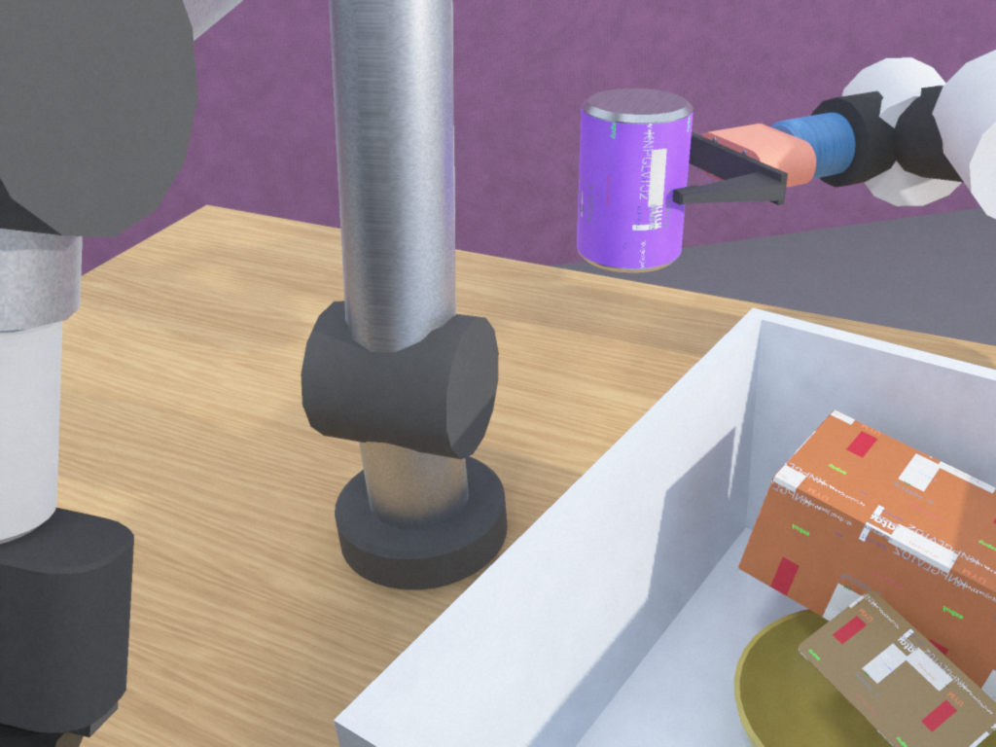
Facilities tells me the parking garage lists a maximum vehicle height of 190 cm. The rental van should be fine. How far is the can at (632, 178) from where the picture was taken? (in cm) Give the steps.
Physical size ≈ 7.2 cm
Opposite edges: (578, 178), (685, 182)
Size in pixels = √((685 − 578)² + (182 − 178)²) = 107 px
Focal length ≈ 1060 px
Distance from the camera = focal length × physical size ÷ size in pixels = 1060 × 7.2 ÷ 107 = 71.3 cm
